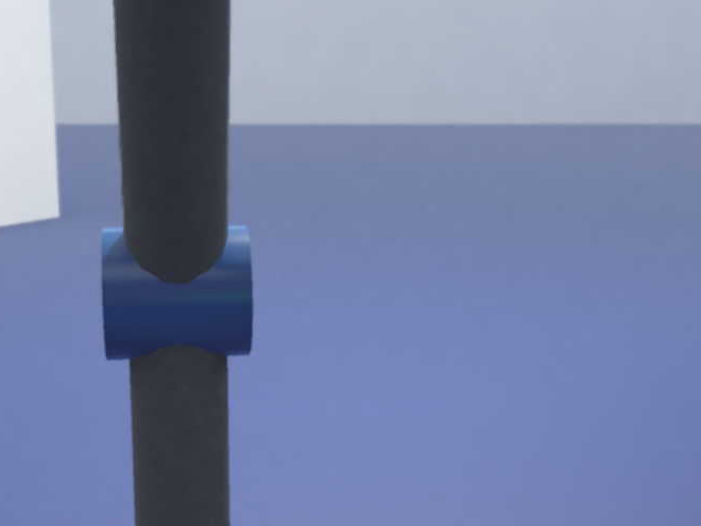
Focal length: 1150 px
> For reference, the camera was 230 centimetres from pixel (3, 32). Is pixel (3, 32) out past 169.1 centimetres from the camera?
Yes.
